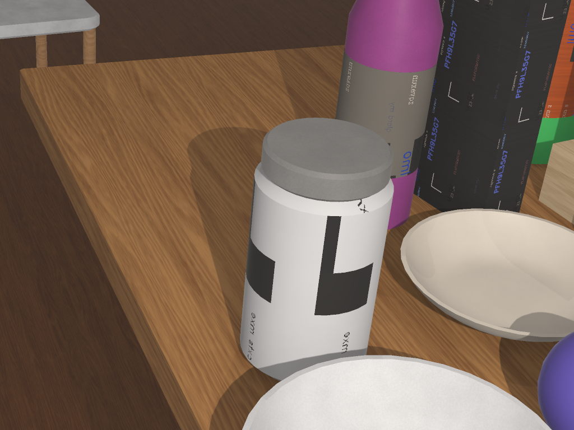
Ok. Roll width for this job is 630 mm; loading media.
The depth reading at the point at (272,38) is 3534 mm.
